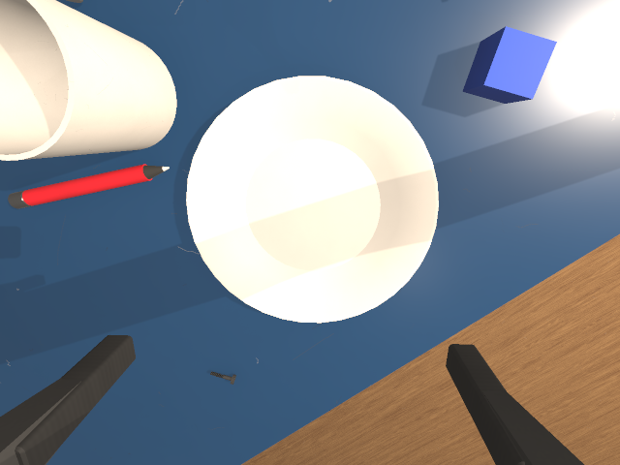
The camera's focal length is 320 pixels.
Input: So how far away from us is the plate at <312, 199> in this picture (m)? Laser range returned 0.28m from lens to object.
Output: 0.28m
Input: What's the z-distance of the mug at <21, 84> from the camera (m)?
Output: 0.22m
